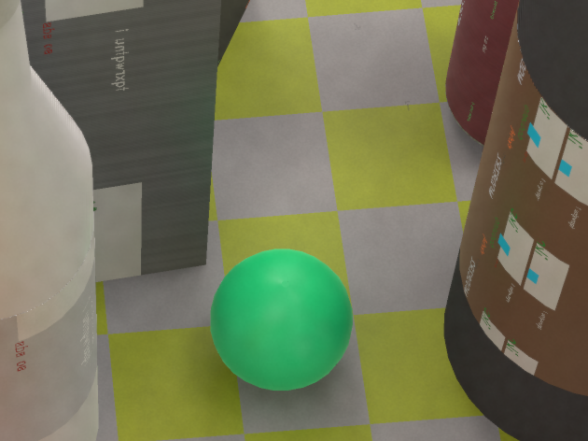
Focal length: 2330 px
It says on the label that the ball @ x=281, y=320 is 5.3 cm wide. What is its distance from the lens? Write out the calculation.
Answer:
Physical span: about 5.3 cm (as stated)
Edge pixels: (210, 319), (352, 319)
Span in the image = 352 - 210 = 142 px
Depth = focal length * physical span / span in the image = 2330 * 5.3 / 142 = 87.0 cm
